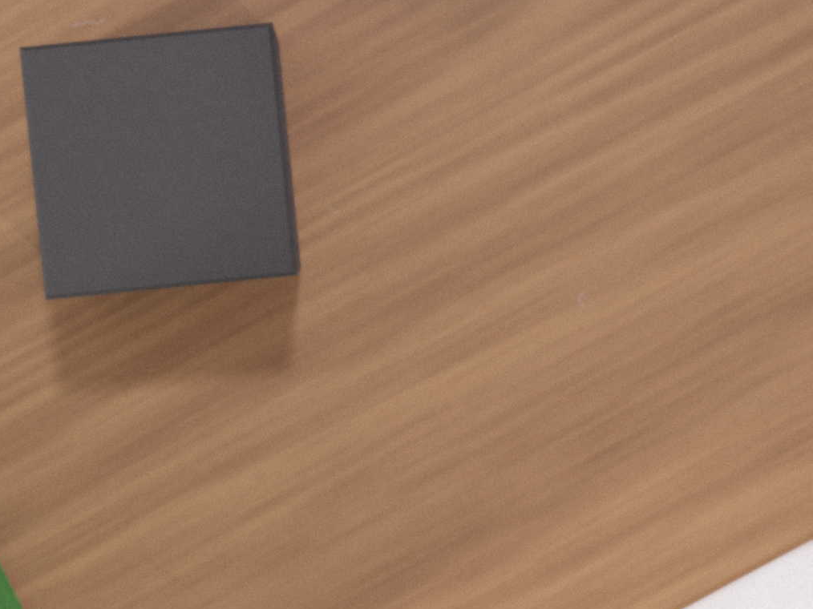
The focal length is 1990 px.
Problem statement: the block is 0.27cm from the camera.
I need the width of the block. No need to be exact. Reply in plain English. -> It measures about 4cm.
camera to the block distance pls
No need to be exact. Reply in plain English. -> That 0.27cm doesn't fit this picture. I'd estimate 34cm.
